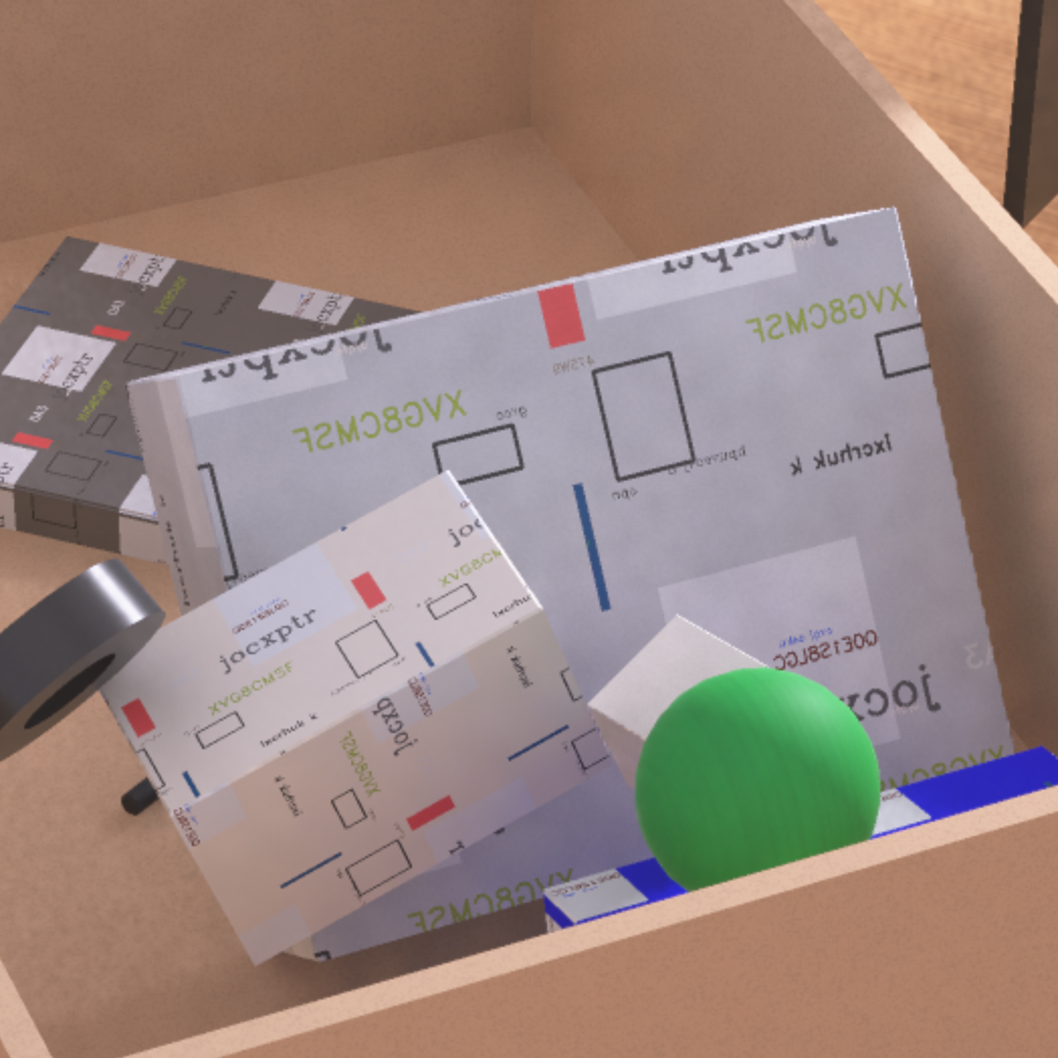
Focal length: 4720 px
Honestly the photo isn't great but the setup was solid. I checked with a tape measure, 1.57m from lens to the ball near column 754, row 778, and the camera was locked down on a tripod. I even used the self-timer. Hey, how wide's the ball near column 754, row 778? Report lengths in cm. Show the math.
Depth ≈ 157.0 cm (as stated)
Edges: (637, 803), (867, 736)
Size in the image = sqrt((867 - 637)^2 + (803 - 736)^2) = 240 px
Real size = depth * size in the image / focal length = 157.0 * 240 / 4720 = 8.0 cm
